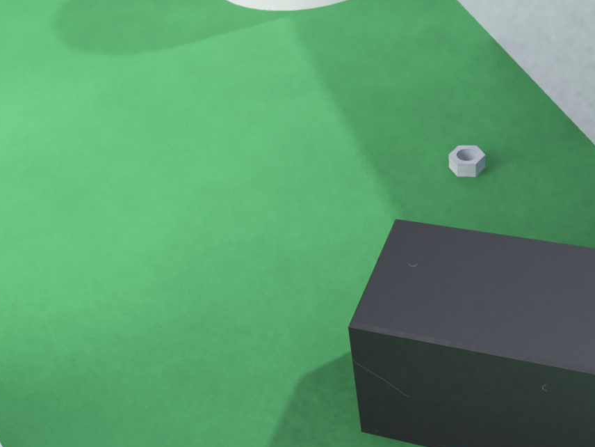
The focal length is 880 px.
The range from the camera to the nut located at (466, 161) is 10.6 inches.
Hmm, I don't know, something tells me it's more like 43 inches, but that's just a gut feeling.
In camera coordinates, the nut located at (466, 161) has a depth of 10.6 inches.
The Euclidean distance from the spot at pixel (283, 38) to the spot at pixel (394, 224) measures 6.7 inches.
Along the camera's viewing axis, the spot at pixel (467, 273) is 7.4 inches out.
